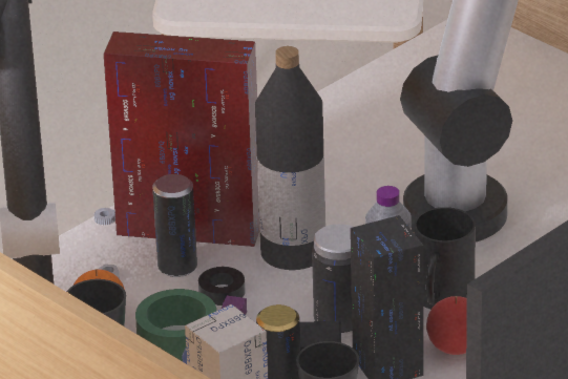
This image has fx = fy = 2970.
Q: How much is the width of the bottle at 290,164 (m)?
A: 0.09
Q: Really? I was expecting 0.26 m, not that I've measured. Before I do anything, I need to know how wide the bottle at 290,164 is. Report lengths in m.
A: 0.09
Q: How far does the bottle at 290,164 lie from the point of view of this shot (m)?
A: 3.84
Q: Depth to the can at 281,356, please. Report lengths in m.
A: 3.63
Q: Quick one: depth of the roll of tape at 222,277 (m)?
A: 3.91
